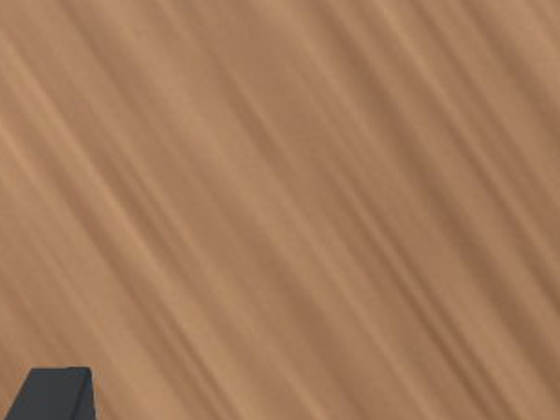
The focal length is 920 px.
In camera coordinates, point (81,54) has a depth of 15.2 centimetres.
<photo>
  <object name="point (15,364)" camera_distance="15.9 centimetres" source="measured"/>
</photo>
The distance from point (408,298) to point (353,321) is 1 centimetre.
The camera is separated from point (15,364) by 15.9 centimetres.
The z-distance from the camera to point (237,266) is 14.8 centimetres.
